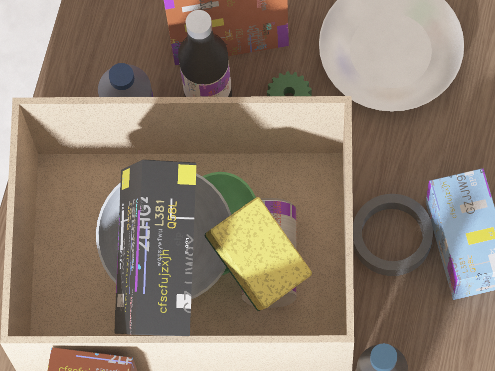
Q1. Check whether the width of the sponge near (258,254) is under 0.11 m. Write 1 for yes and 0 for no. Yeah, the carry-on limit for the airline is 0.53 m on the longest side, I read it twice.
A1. 1

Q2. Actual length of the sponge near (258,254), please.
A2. 0.11 m

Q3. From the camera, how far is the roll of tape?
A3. 2.41 m

